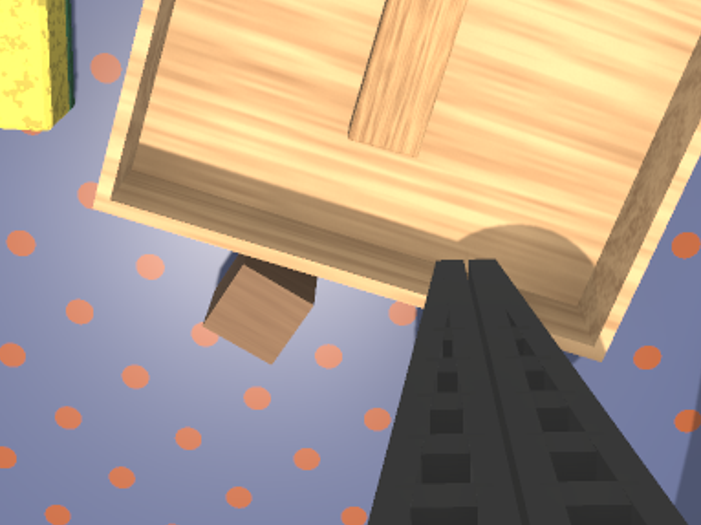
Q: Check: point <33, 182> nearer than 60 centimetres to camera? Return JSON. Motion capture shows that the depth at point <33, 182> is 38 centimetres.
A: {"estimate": true}
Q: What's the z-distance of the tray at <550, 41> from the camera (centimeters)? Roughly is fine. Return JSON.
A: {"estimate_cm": 35}
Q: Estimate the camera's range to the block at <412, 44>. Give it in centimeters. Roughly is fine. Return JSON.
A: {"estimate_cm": 33}
